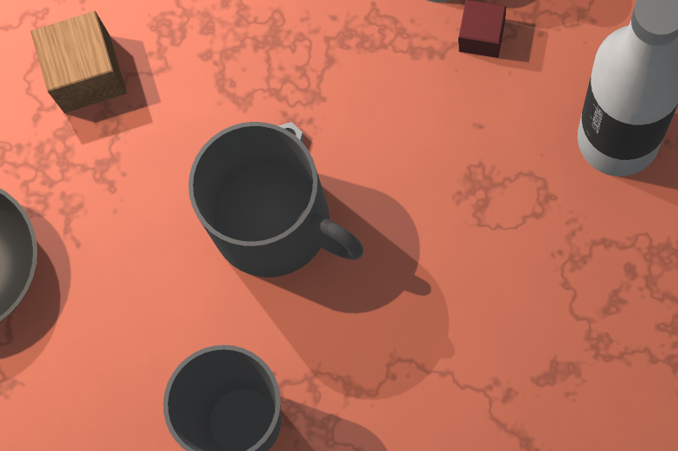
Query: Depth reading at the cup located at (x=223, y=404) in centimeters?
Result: Approximately 104.7 cm.
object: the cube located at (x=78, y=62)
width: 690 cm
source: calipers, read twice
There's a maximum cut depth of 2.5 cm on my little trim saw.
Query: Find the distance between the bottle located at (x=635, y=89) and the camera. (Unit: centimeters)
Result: Approximately 92.7 cm.
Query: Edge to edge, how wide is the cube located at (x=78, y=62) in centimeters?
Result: 690 cm can't be right. It looks like about 5.3 cm.
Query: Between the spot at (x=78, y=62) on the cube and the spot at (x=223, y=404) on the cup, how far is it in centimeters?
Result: Approximately 26.2 cm.
